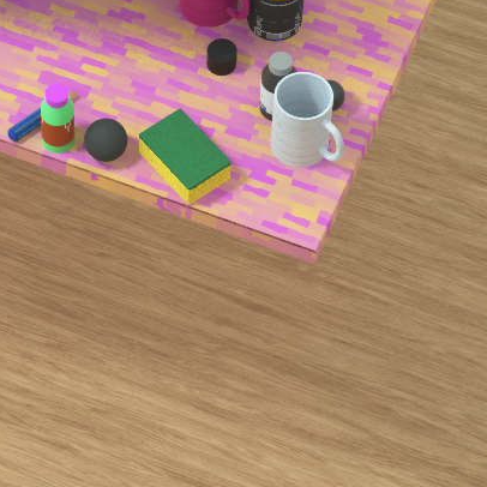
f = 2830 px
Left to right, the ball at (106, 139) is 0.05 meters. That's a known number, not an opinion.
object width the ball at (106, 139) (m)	0.05
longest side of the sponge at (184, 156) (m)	0.11
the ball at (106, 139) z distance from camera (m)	3.37
